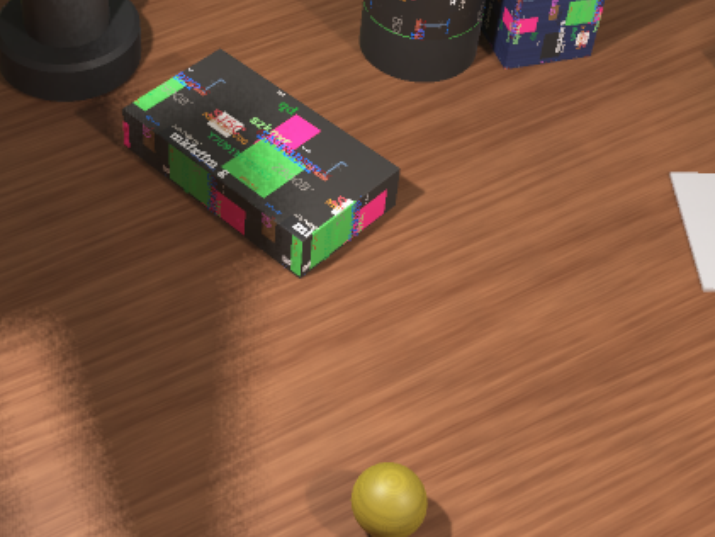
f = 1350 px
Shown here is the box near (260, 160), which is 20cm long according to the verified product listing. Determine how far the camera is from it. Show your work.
Actual span = 20.0 cm (given)
Edges: (166, 83), (360, 232)
Apparent span = sqrt((360 - 166)**2 + (232 - 83)**2) = 245 px
Depth = focal length * actual span / apparent span = 1350 * 20.0 / 245 = 110.2 cm
